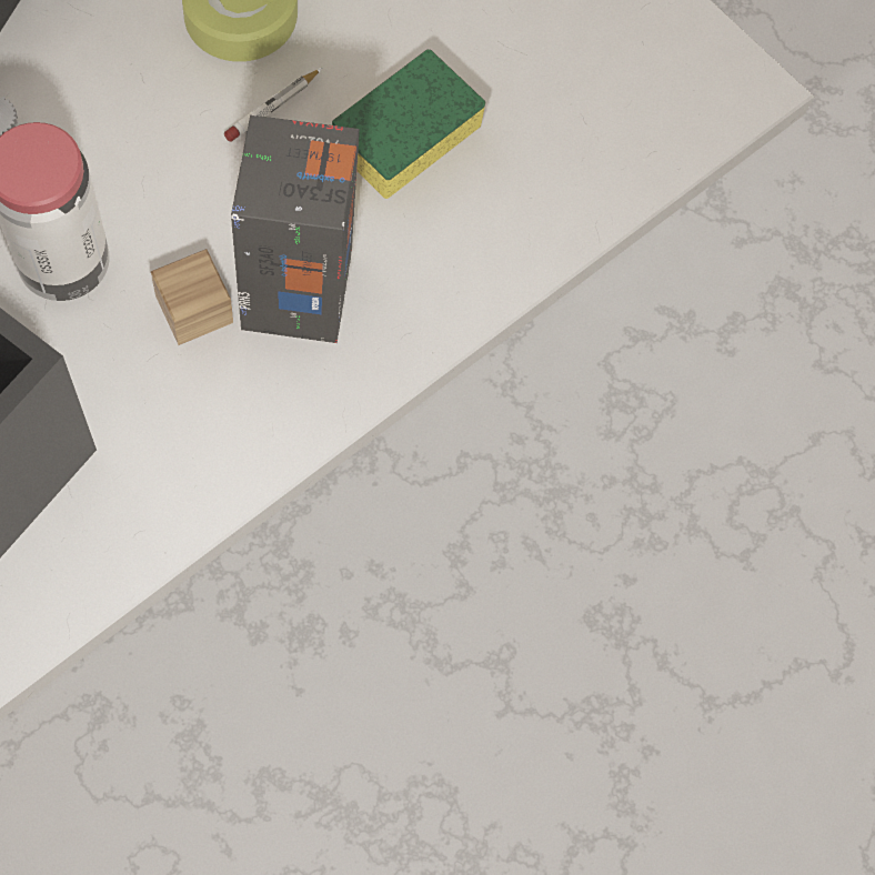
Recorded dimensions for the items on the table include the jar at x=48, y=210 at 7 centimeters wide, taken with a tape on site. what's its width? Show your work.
Actual size ≈ 7.0 cm (from the question)
There's nothing to calculate: the width is 7.0 cm.
